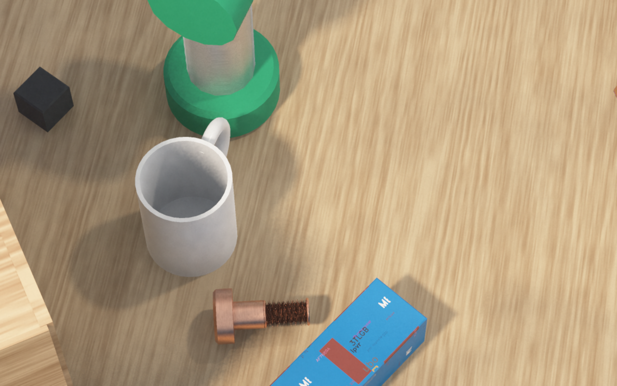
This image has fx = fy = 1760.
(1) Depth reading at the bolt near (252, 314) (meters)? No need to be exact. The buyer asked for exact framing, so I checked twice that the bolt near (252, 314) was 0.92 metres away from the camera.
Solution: 0.92 metres
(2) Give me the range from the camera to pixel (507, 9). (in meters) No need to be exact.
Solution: 1.04 metres
